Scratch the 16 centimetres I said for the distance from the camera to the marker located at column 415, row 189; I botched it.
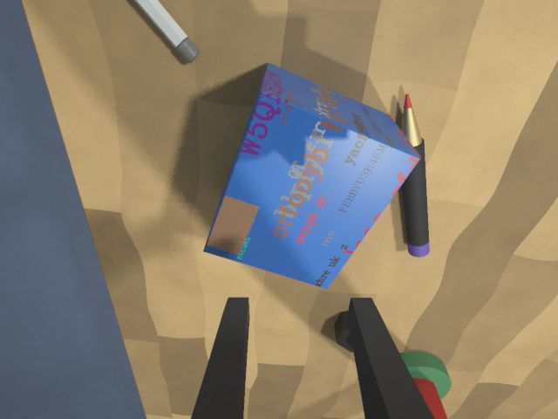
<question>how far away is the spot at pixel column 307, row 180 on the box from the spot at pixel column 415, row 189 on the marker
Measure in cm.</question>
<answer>~9.8 centimetres</answer>
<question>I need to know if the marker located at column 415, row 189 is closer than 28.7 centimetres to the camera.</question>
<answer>yes</answer>
